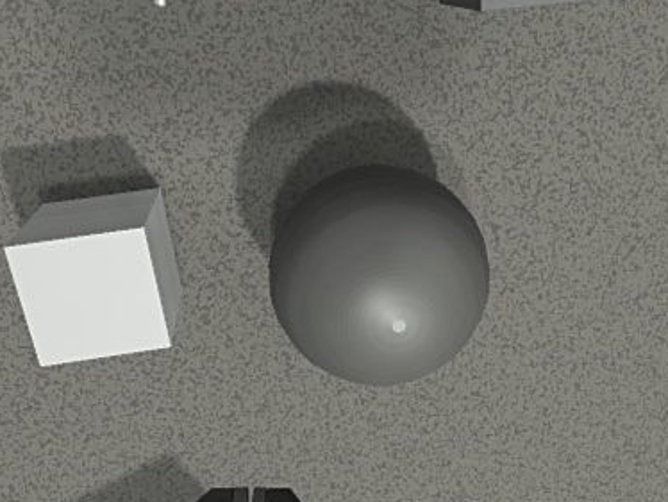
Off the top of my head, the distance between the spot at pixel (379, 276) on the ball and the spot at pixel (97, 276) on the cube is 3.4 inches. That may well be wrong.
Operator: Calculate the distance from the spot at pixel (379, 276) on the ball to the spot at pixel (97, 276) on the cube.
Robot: Straight line: 3.2 inches.
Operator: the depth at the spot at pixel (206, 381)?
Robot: Around 10.3 inches.
